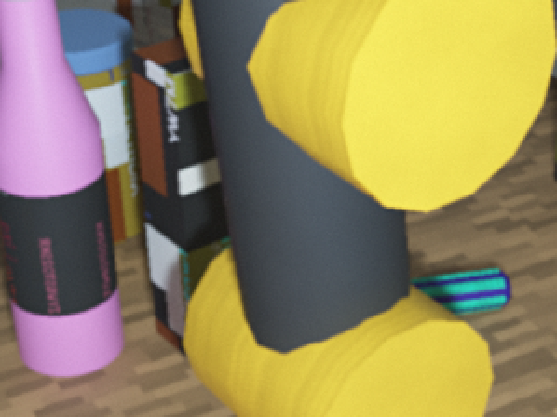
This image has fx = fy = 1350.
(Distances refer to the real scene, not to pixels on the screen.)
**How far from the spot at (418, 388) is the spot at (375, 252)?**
roughly 0.064 meters

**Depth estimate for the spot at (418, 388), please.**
roughly 0.538 meters

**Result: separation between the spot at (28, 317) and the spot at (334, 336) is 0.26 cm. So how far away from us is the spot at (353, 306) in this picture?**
roughly 0.519 meters

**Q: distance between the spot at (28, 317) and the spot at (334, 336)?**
That 0.26 cm doesn't fit this picture. I'd estimate 0.26 meters.

